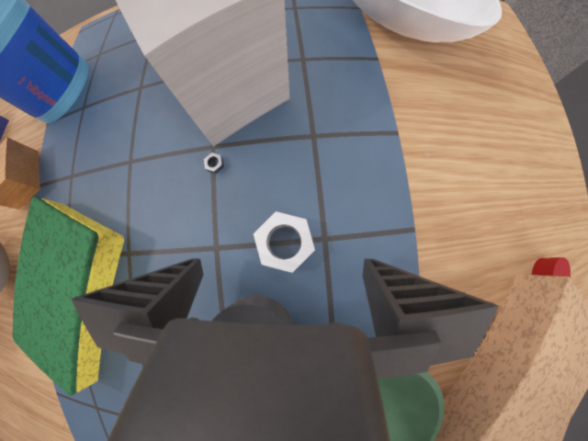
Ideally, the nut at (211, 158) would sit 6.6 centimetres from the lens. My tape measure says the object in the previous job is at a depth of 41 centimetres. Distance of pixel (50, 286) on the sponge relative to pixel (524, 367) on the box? 26 centimetres
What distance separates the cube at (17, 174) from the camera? 12.2 centimetres
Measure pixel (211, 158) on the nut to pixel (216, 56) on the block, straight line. 6.5 centimetres
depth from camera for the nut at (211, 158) 14.1 centimetres
